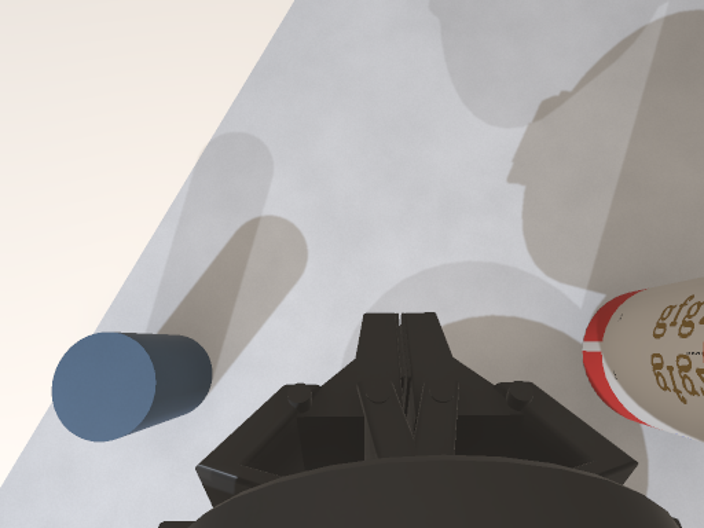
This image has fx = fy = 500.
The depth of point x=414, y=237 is 218 millimeters.
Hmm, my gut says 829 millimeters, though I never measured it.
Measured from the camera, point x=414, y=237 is 218 millimeters away.
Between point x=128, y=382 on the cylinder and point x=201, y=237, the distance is 81 millimeters.
